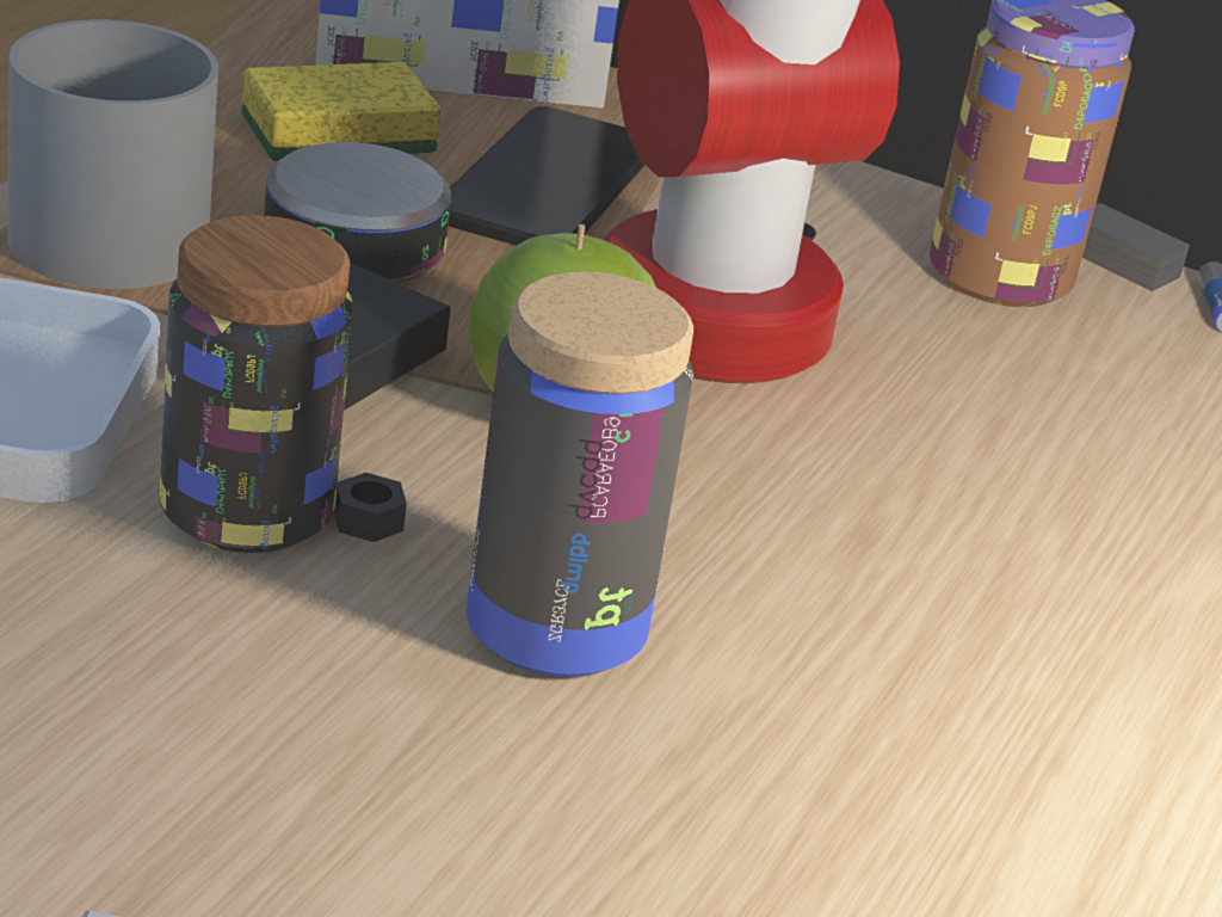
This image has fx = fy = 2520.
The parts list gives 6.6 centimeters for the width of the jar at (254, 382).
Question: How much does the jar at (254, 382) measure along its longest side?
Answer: roughly 12.6 centimeters

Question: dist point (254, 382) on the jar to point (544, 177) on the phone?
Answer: roughly 36.6 centimeters

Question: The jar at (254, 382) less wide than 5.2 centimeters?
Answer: no

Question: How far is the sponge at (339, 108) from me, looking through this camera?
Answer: roughly 124.2 centimeters

